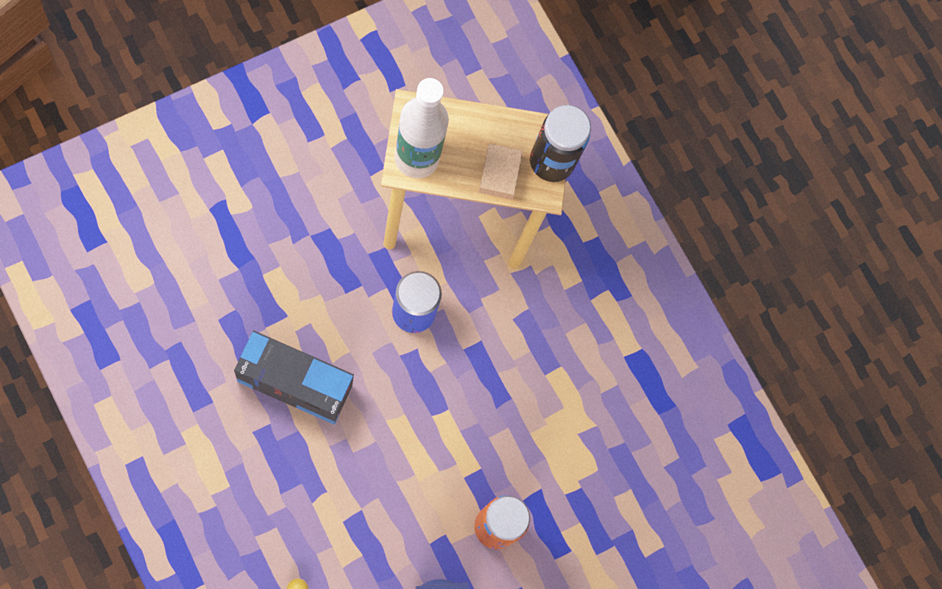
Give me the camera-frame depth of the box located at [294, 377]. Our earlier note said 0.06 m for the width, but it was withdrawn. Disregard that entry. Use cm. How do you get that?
Physical size: about 8.0 cm
Edges: (282, 401), (304, 352)
Size in the image = sqrt((304 - 282)^2 + (401 - 352)^2) = 54 px
Focal length: about 1430 px
Depth = focal length * physical size / size in the image = 1430 * 8.0 / 54 = 211.9 cm
